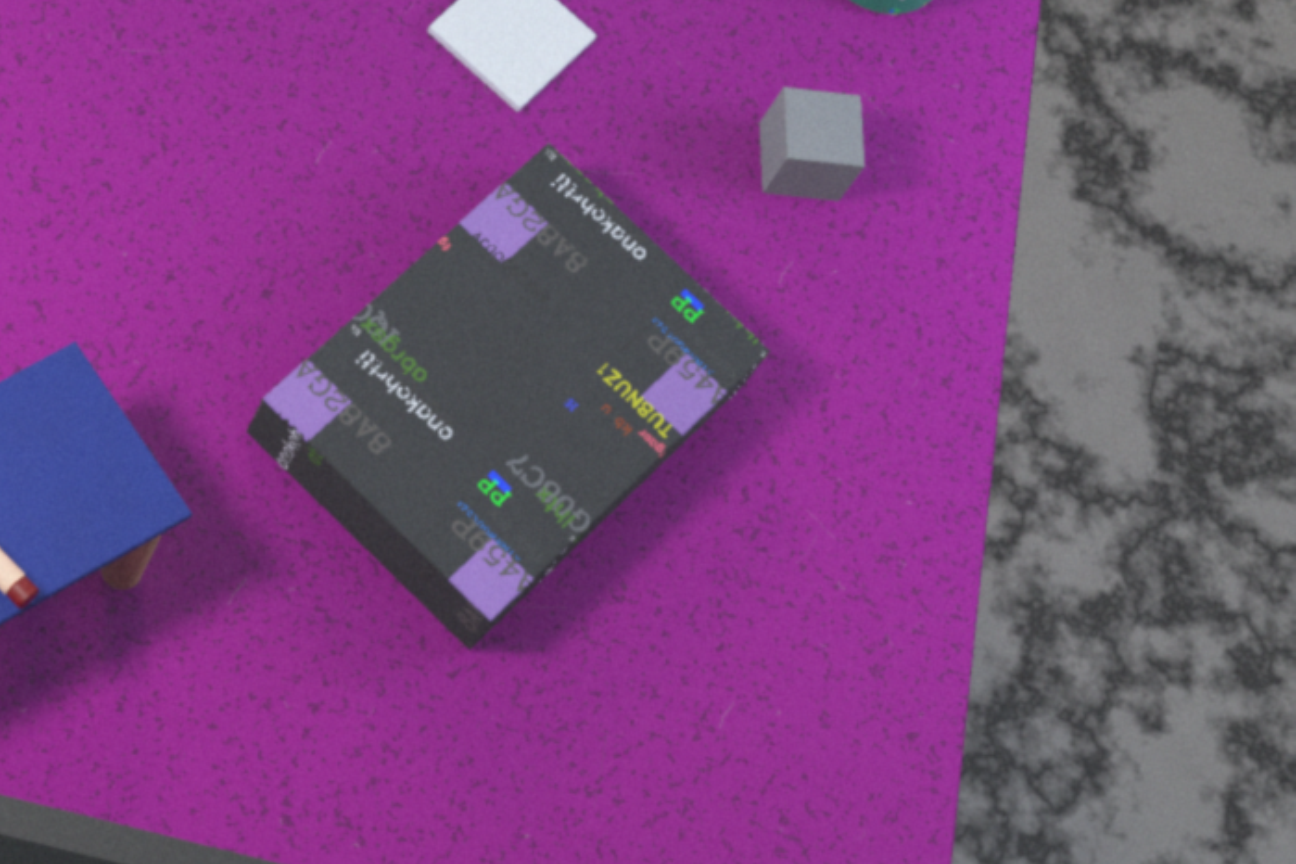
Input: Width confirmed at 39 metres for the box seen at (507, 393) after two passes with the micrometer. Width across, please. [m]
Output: 39 metres can't be right. It looks like about 0.19 metres.
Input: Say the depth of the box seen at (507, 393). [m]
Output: 2.54 metres
